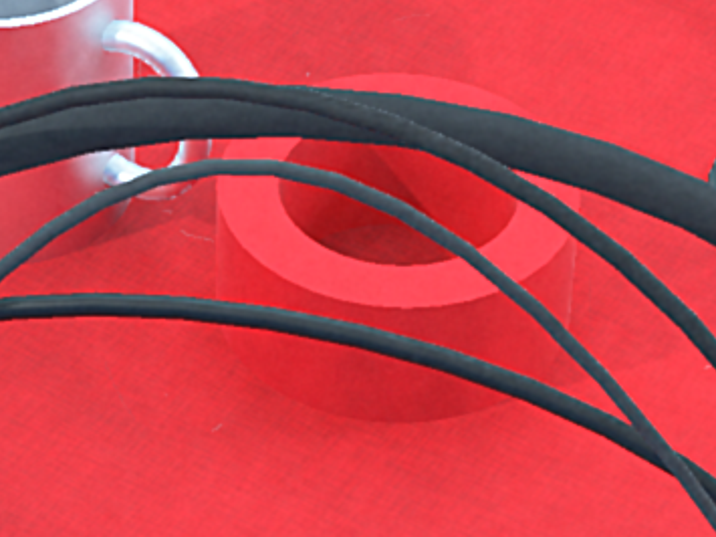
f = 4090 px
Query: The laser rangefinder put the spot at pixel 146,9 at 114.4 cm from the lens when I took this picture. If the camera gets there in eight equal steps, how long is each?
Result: 14.3 cm
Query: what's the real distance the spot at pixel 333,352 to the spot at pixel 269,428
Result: approx. 2.7 cm
